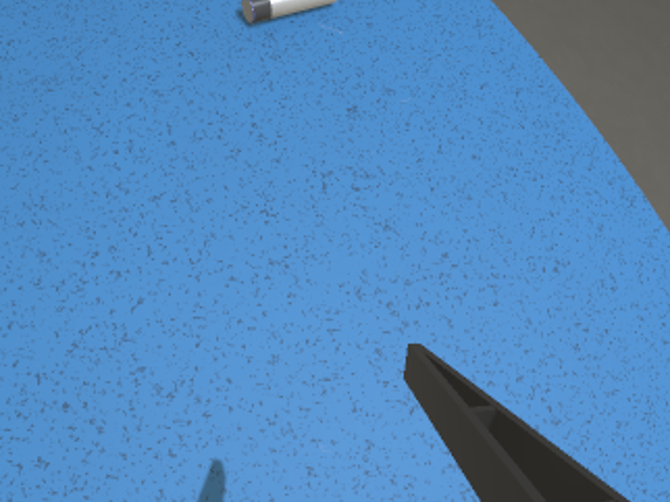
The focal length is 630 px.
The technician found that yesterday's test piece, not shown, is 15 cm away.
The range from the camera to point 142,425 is 20.3 cm.
